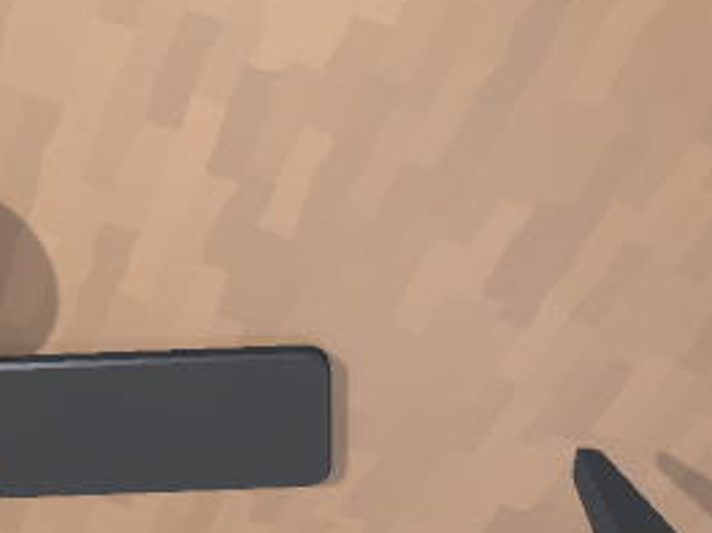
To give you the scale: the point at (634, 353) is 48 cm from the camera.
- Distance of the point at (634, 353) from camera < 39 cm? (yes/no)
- no
